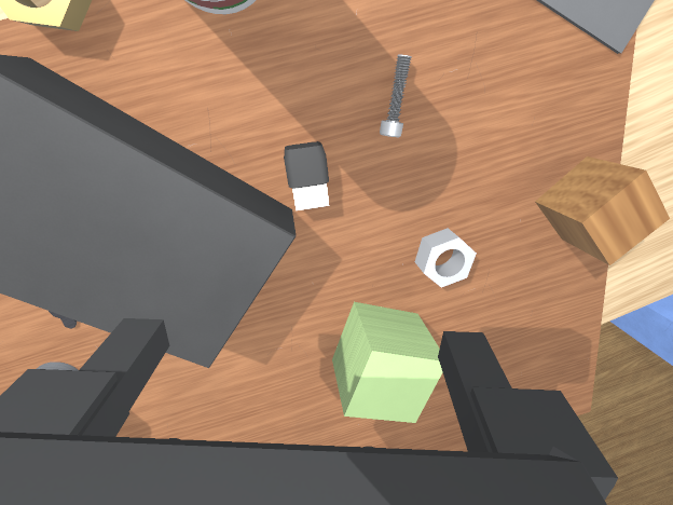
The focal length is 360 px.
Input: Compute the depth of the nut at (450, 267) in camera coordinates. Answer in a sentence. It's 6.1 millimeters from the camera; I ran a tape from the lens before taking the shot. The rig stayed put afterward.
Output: Roughly 249 millimeters. The 6.1 millimeters figure must have the wrong number or unit.
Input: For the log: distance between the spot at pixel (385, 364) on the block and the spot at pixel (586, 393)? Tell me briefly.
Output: About 255 millimeters.
